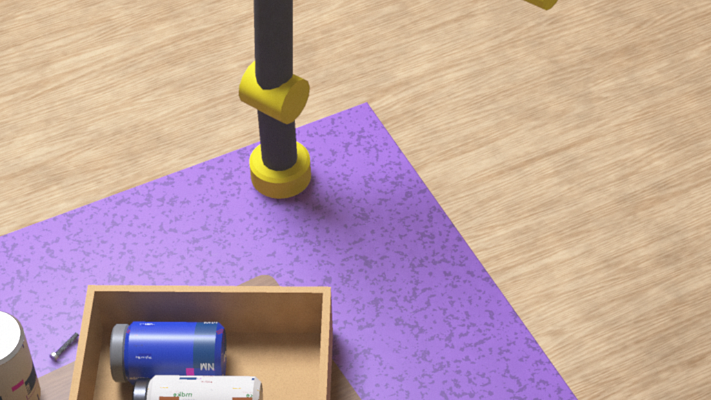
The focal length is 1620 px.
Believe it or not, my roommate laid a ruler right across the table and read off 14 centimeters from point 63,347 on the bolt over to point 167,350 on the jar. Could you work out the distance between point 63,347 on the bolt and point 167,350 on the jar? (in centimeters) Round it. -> 14 centimeters
